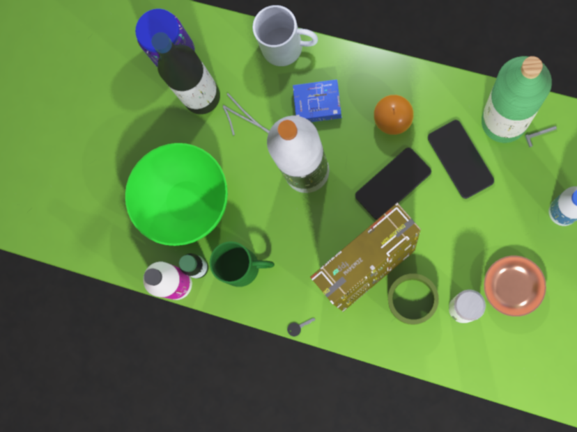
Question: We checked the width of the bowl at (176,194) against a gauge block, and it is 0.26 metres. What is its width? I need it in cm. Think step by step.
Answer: True span ~ 26.0 cm (as stated)
There's nothing to calculate: the width is 26.0 cm.
